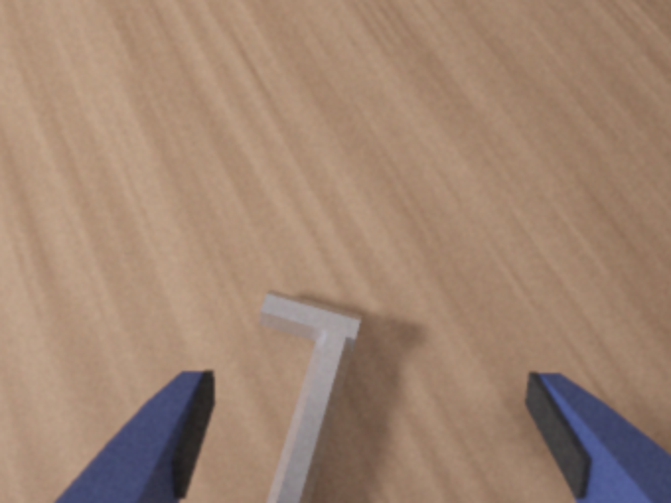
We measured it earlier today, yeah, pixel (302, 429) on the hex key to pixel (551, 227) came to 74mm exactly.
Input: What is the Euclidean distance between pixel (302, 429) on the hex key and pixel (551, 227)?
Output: No need to estimate: it's 74mm.
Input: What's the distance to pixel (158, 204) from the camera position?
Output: The depth is 141mm.
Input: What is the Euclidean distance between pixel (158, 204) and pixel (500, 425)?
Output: It comes to 91mm.
